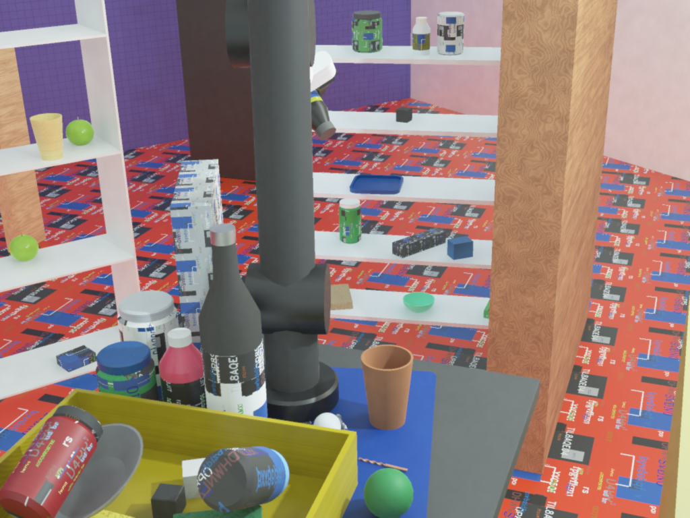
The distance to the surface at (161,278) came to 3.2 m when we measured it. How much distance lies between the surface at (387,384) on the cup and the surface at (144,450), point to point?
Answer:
0.327 m
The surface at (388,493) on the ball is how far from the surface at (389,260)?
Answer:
1.772 m
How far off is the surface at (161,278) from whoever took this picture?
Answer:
3.2 m
